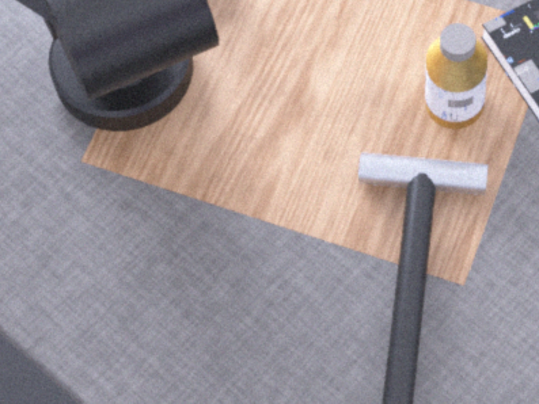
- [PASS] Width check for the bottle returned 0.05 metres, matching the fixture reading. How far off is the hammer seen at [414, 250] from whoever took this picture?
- 1.45 metres.
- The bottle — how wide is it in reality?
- 0.05 metres.
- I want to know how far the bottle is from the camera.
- 1.46 metres.
